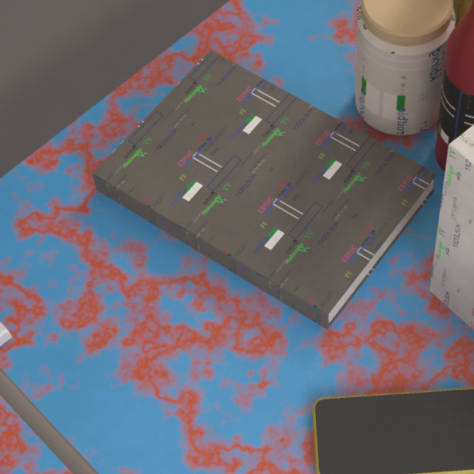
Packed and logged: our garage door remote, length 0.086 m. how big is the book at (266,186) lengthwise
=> ~0.237 m
